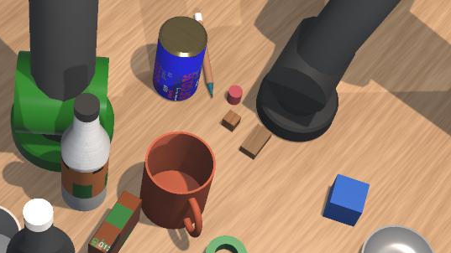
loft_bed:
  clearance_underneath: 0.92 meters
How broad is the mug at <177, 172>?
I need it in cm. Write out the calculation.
Distance from the camera ≈ 130.0 cm
Edges: (143, 174), (209, 189)
Apparent size = √((209 − 143)² + (189 − 174)²) = 68 px
Focal length ≈ 1020 px
Real size = distance from the camera × apparent size / focal length = 130.0 × 68 / 1020 = 8.7 cm
